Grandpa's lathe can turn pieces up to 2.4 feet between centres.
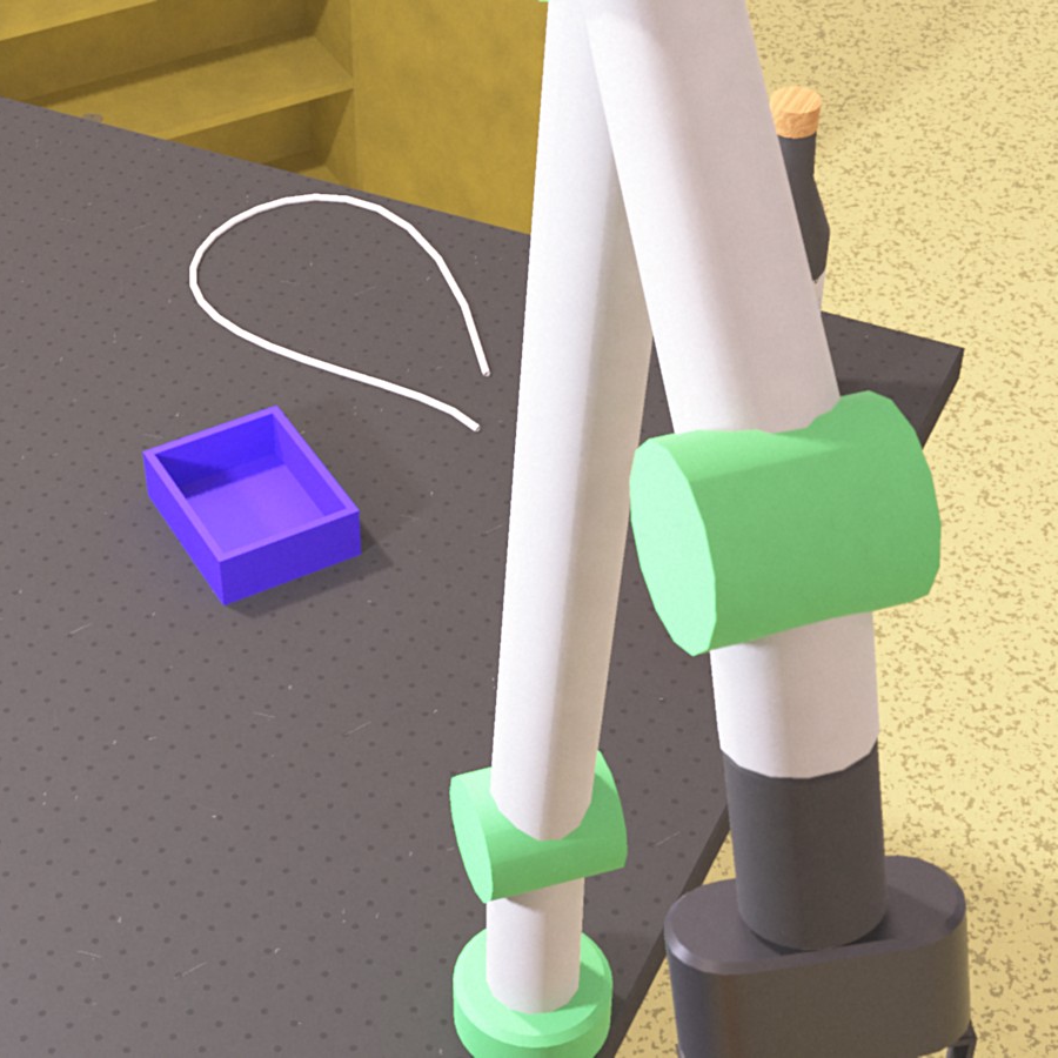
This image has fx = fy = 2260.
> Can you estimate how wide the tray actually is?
about 0.3 feet
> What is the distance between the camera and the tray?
about 4.7 feet
